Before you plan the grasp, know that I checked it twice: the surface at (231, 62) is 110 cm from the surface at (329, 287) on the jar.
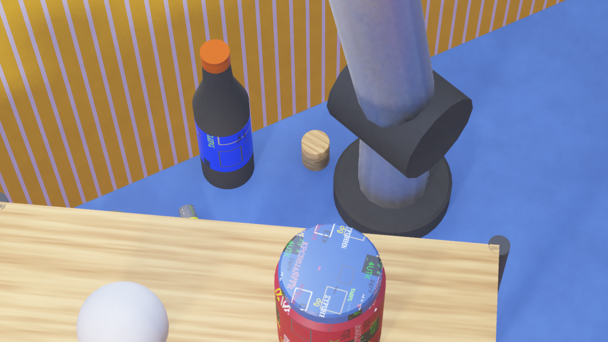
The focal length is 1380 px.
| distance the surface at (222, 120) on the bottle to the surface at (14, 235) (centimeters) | 31.4 |
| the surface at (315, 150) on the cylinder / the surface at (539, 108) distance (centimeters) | 26.8 |
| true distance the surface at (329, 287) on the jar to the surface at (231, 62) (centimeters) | 110 |
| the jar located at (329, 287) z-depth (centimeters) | 98.8 |
